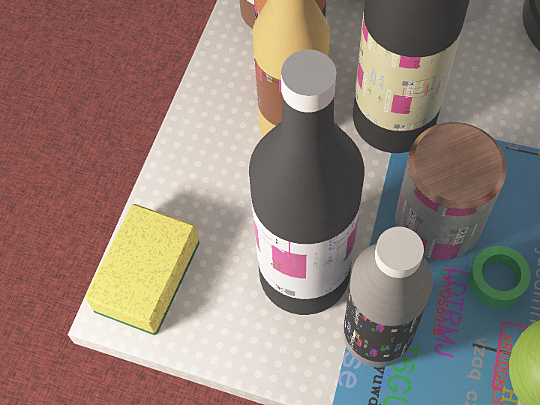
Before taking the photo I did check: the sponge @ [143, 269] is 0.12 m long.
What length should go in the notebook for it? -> 0.12 m.
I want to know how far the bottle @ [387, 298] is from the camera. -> 0.78 m.
